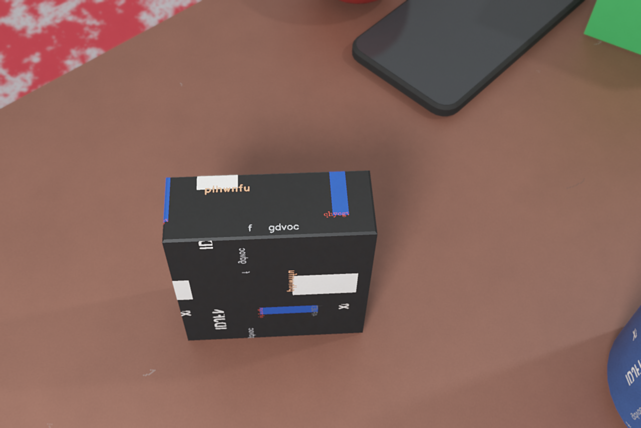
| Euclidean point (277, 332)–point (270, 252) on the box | 64 mm. |
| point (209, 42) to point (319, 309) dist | 188 mm. |
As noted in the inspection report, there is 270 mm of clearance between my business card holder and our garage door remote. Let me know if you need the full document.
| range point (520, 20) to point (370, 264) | 215 mm. |
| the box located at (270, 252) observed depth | 284 mm. |
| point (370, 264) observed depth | 295 mm. |
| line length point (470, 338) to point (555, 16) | 204 mm. |
